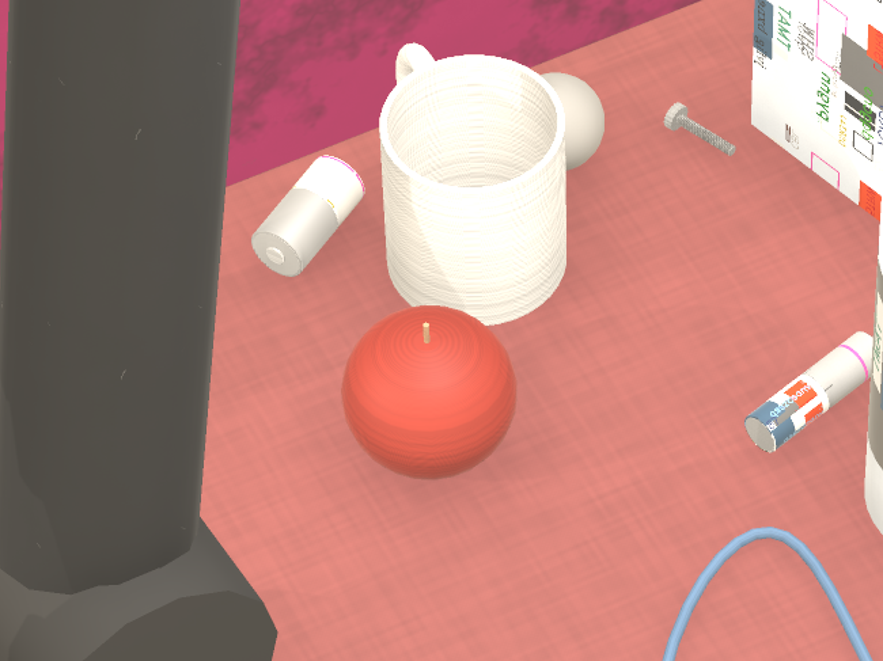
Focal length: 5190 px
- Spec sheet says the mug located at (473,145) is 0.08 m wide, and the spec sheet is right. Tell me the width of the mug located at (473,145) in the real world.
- 0.08 m
